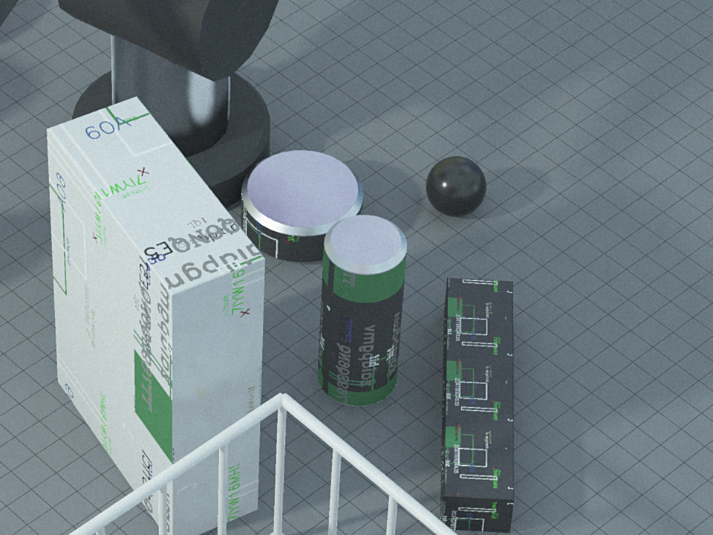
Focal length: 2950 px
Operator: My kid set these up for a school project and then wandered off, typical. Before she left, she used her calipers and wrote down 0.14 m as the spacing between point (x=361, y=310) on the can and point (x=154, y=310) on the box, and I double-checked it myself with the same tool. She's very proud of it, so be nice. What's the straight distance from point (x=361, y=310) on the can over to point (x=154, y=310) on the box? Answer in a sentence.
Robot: Going straight from point (x=361, y=310) on the can to point (x=154, y=310) on the box covers 0.14 m.
